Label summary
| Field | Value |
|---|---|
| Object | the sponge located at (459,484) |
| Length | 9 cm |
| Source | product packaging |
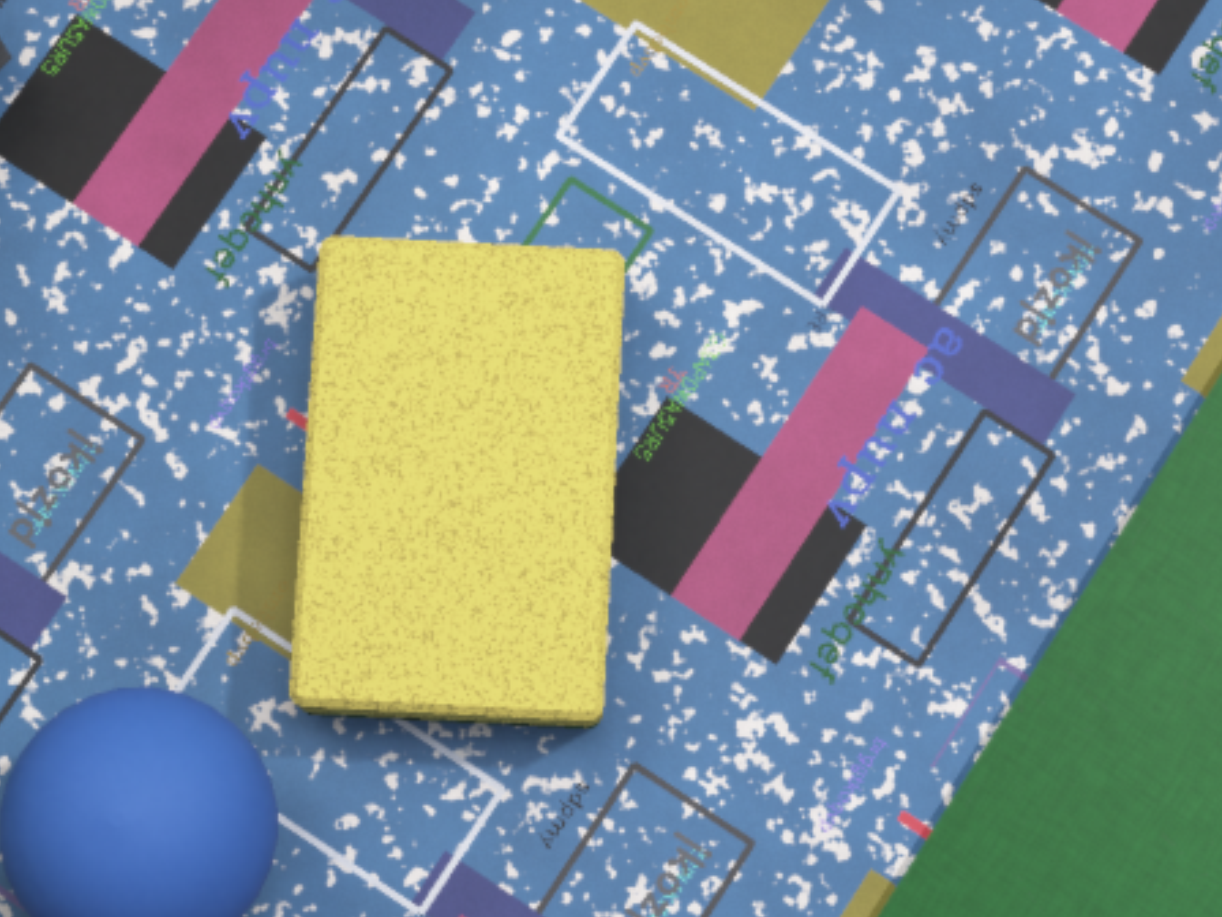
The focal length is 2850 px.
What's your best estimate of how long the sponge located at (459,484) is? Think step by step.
Actual span: about 9.0 cm (given)
No estimate is needed, so the answer is 9.0 cm.
